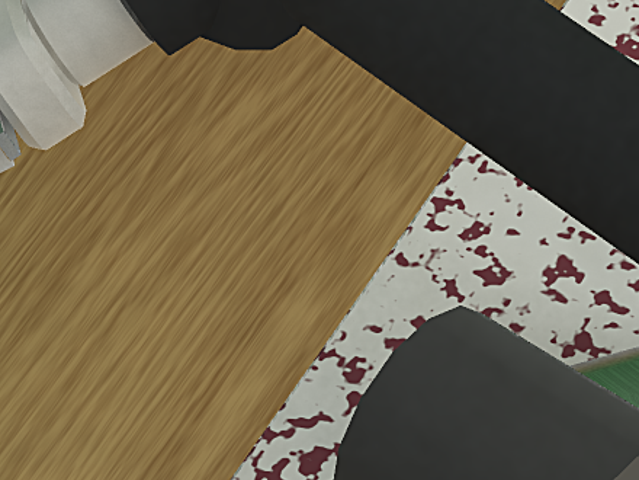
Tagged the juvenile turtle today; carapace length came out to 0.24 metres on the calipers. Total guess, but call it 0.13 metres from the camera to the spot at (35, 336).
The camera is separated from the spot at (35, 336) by 3.84 metres.
